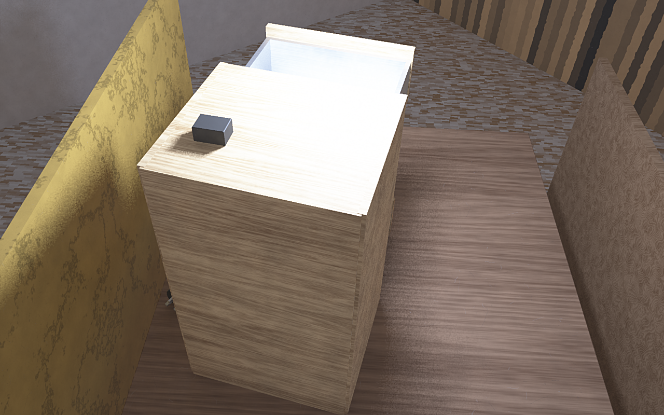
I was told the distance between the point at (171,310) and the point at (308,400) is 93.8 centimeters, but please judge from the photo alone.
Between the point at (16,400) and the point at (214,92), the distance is 49.2 centimeters.
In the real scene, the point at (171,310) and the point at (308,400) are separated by 33.5 centimeters, point to point.
